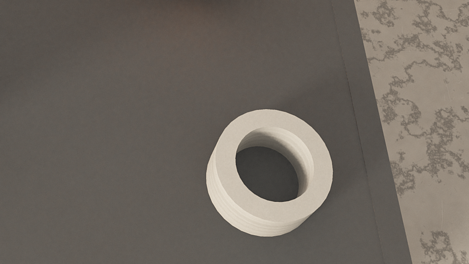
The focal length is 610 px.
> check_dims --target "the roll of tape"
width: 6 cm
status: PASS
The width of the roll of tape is 6 cm.
